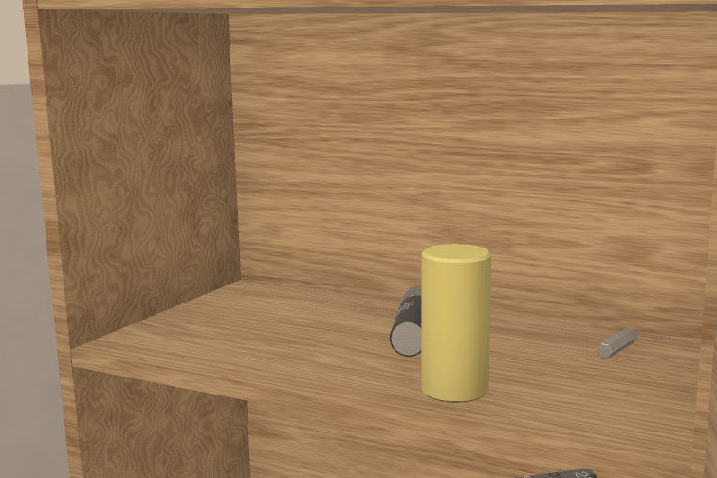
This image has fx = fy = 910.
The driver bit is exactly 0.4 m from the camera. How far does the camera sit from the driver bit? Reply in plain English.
The driver bit sits 0.4 m from the camera.
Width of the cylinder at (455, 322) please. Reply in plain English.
The width of the cylinder at (455, 322) is 0.026 m.
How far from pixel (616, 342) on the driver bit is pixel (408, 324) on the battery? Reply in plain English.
The vector from pixel (408, 324) on the battery to pixel (616, 342) on the driver bit has a length of 0.092 m.
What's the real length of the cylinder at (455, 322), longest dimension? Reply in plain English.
The span of the cylinder at (455, 322) along its longest direction is 0.061 m.
